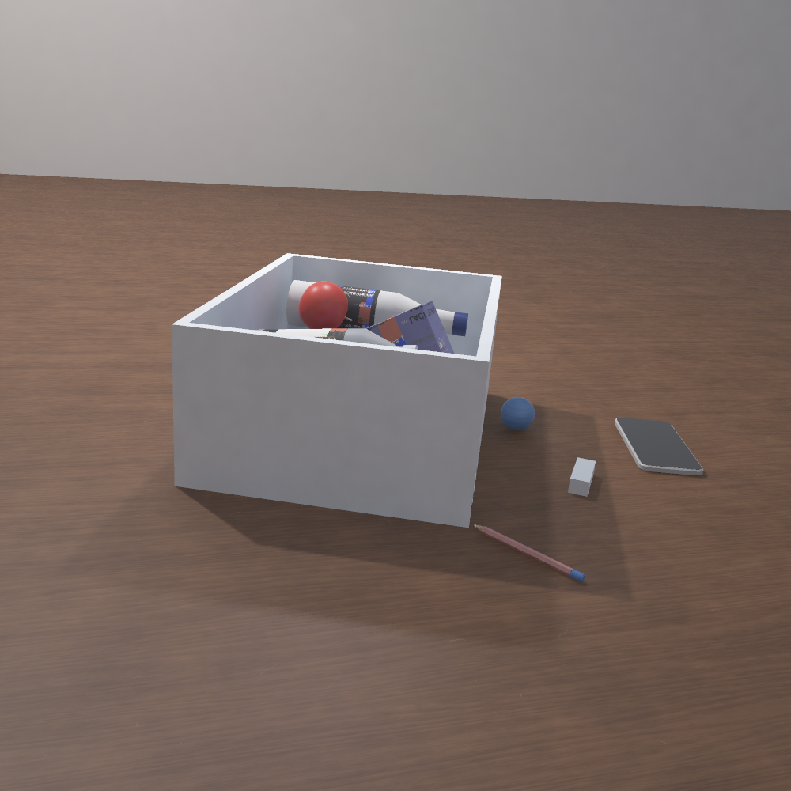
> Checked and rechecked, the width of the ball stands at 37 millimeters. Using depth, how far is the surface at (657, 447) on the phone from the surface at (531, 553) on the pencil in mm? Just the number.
300
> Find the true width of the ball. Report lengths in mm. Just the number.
37
